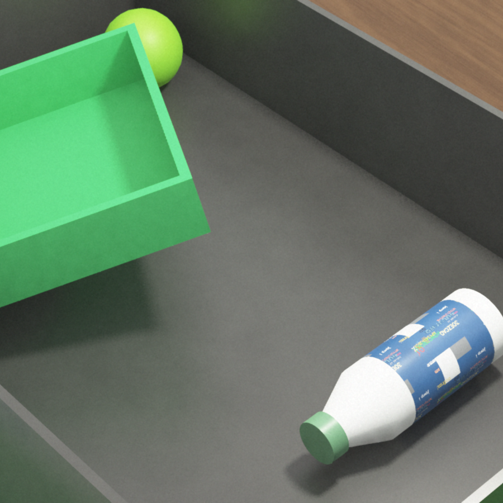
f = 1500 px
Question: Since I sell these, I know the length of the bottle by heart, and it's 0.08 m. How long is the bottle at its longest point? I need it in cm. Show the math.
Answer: Real span = 8.0 cm (your figure)
No estimate is needed, so the answer is 8.0 cm.
